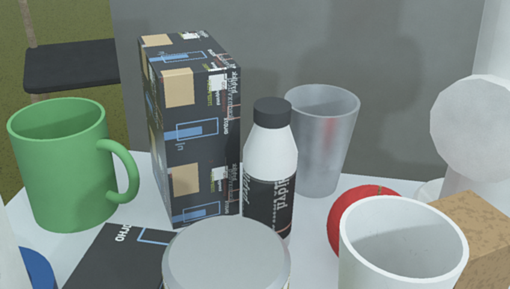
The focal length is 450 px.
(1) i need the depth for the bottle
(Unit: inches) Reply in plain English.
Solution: Somewhere near 14.1 in.
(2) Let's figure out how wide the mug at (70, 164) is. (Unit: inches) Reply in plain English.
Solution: Just about 3.7 in.
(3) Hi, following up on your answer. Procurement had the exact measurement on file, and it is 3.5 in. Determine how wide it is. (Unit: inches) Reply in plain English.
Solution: It's 3.5 in, as stated.
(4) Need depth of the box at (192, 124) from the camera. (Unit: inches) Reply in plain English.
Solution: It's 14.1 in away.
